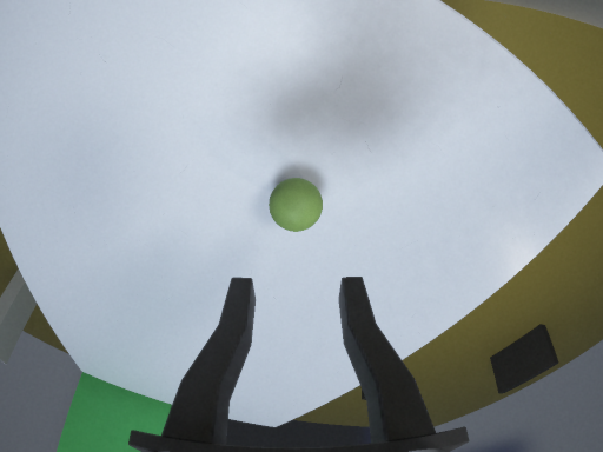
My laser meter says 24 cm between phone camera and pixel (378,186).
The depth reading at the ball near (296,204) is 21 cm.
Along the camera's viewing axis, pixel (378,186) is 24 cm out.
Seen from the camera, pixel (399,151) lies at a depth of 22 cm.
